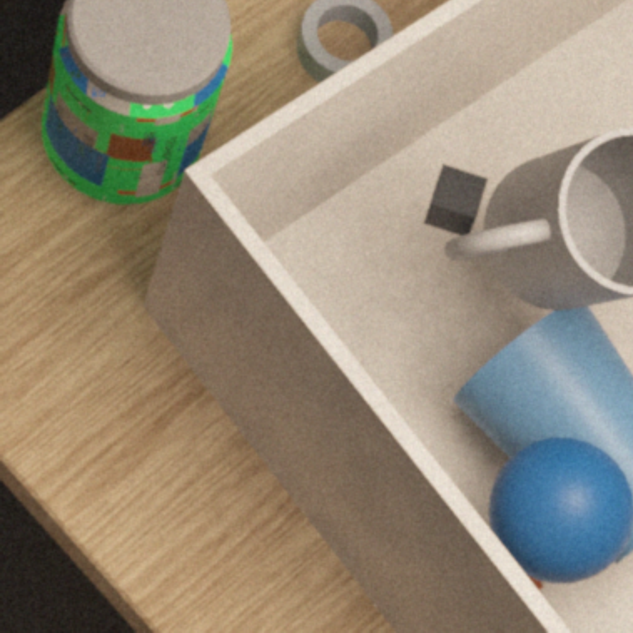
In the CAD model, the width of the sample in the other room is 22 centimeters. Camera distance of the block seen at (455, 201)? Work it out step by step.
True size ≈ 2.2 cm
Opposite edges: (433, 193), (479, 208)
Size in the image = sqrt((479 - 433)^2 + (208 - 193)^2) = 48 px
Focal length ≈ 2550 px
Distance = focal length * true size / size in the image = 2550 * 2.2 / 48 = 116.9 cm
